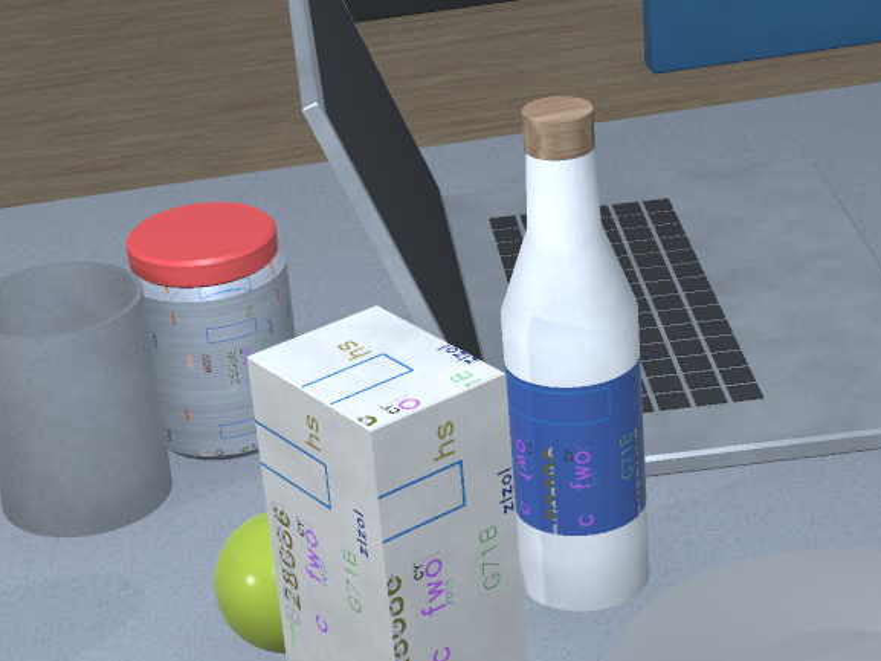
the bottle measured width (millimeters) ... 58
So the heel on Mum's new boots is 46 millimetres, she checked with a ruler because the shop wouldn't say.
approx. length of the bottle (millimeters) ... 235
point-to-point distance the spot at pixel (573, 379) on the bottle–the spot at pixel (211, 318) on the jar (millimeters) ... 237
